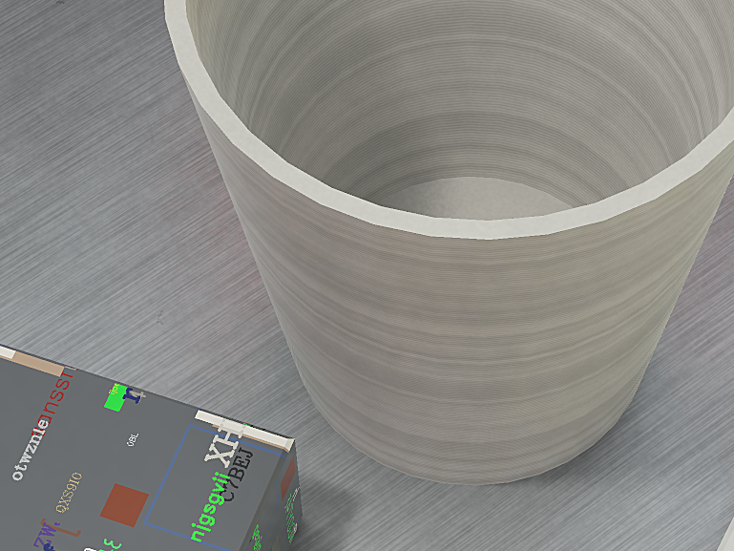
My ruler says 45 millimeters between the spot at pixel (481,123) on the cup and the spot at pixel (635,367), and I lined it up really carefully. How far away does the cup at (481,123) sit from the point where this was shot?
Approx. 341 millimeters.
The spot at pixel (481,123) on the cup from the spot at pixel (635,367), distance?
45 millimeters.
